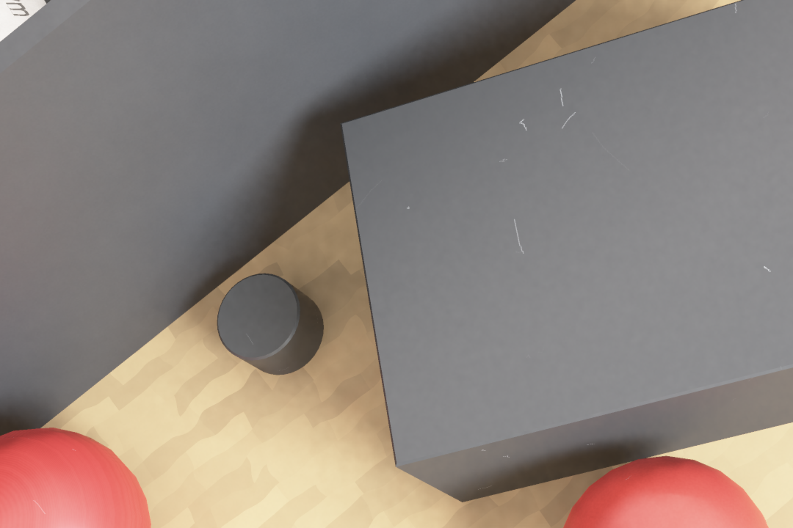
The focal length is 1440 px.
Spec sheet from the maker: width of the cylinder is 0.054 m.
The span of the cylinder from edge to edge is 0.054 m.
